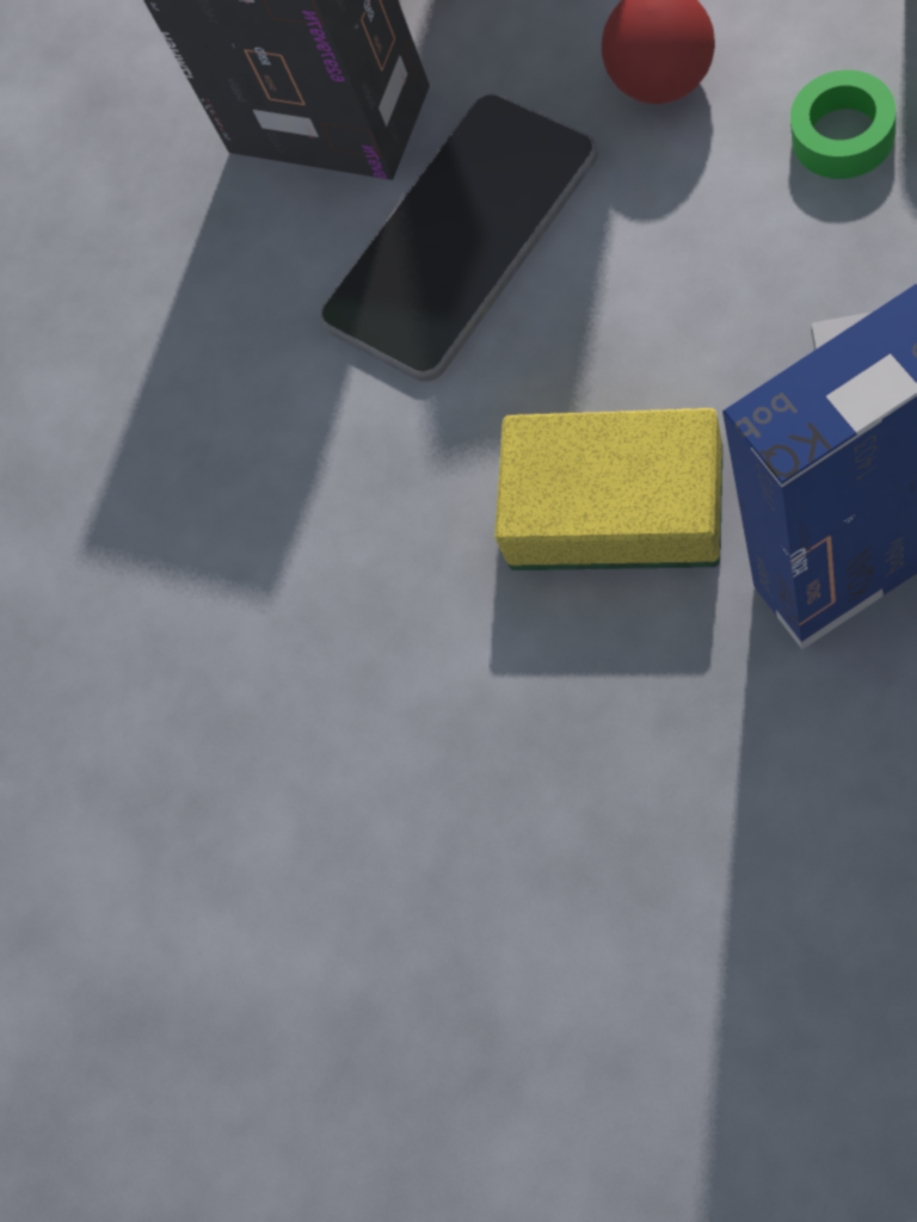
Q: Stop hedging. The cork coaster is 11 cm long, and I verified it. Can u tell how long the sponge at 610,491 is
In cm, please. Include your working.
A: Depth ~ 81.6 cm
Endpoints: (498, 491), (722, 487)
Span in pixels = sqrt((722 - 498)**2 + (491 - 487)**2) = 224 px
Focal length ~ 1810 px
Real span = depth * span in pixels / focal length = 81.6 * 224 / 1810 = 10.1 cm
